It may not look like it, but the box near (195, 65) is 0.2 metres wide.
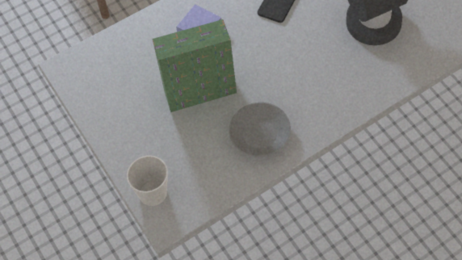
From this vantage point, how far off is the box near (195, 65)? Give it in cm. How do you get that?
Physical span = 20.0 cm (your figure)
Edge pixels: (160, 75), (232, 55)
Apparent span = √((232 - 160)² + (75 - 55)²) = 75 px
Focal length ≈ 970 px
Depth = focal length × physical span / apparent span = 970 × 20.0 / 75 = 258.7 cm
